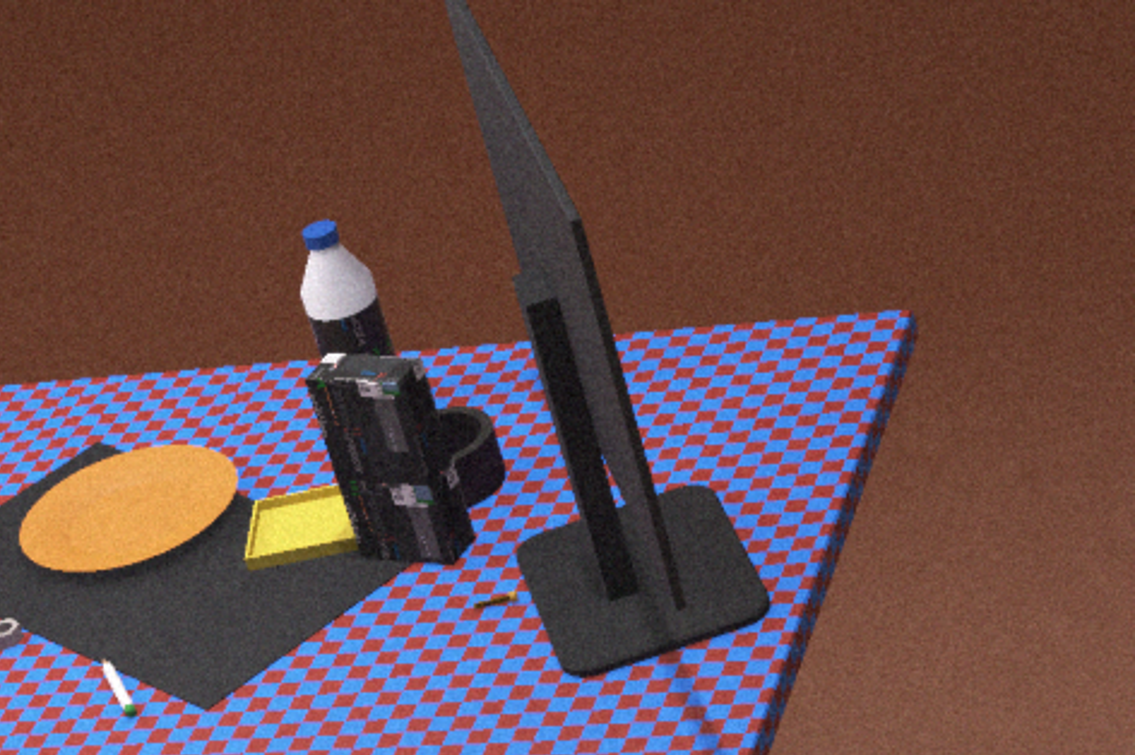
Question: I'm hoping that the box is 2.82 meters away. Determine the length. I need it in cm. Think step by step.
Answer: Distance ~ 312.4 cm
Edge pixels: (359, 357), (422, 562)
Size in pixels = sqrt((422 - 359)**2 + (562 - 357)**2) = 214 px
Focal length ~ 3850 px
Physical size = distance * size in pixels / focal length = 312.4 * 214 / 3850 = 17.4 cm
